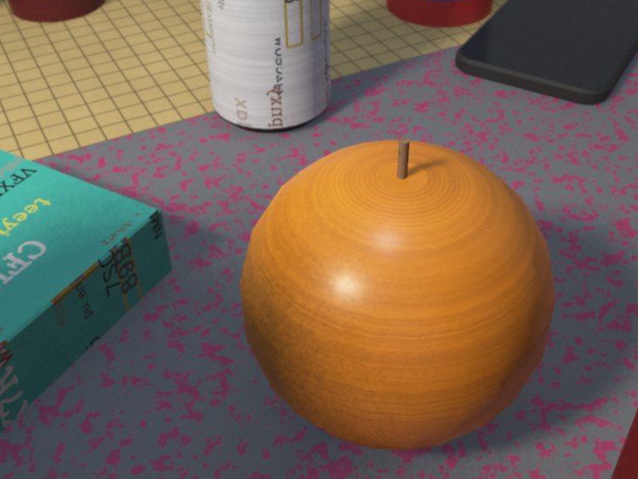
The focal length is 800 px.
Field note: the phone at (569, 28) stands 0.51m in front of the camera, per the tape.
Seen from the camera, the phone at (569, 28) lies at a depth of 0.51m.
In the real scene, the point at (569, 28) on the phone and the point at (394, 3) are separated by 0.12m, point to point.
